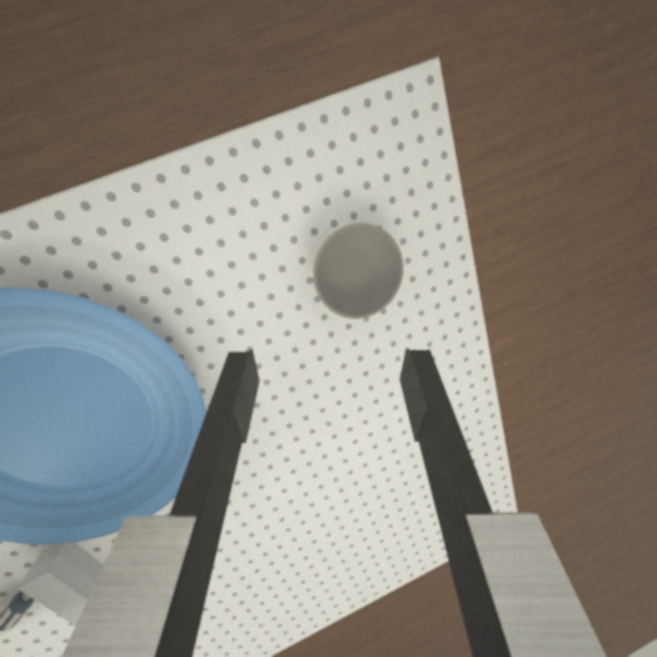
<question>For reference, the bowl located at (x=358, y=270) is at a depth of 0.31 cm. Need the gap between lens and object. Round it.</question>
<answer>Roughly 0.31m. The 0.31 cm figure must have the wrong number or unit.</answer>
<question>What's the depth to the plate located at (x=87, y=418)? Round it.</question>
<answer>Approx. 0.29m</answer>
